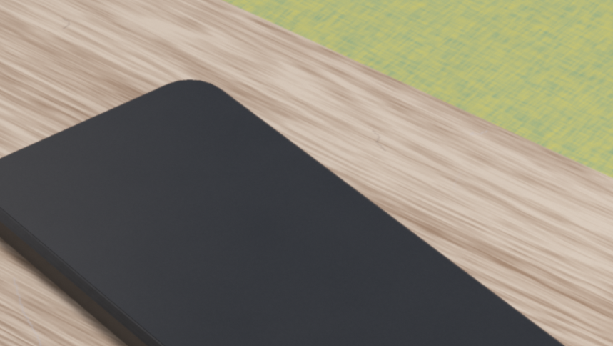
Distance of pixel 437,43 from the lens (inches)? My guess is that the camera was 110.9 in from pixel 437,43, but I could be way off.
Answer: 97
